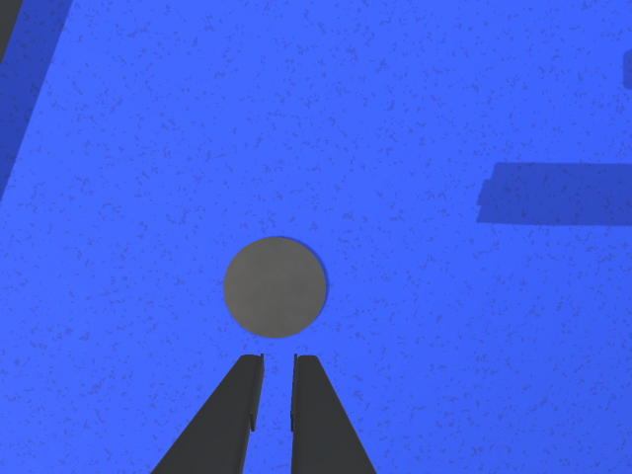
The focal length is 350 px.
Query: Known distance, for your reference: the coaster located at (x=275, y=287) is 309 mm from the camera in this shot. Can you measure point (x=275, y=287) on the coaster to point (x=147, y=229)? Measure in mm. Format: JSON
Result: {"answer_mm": 124}
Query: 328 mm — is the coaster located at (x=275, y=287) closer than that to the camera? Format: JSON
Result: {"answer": true}
